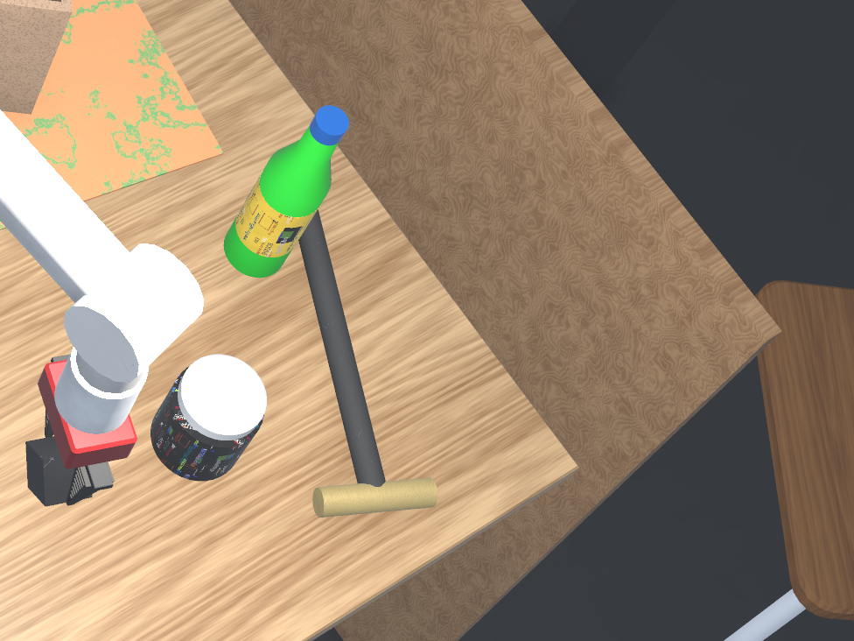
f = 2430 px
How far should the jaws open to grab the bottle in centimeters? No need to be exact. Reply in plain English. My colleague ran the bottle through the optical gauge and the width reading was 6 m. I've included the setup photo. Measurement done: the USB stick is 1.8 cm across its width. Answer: About 6 cm, going by the photo. Is 6 m a typo?
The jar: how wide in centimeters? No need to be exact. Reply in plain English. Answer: I'd put it at 8 cm.
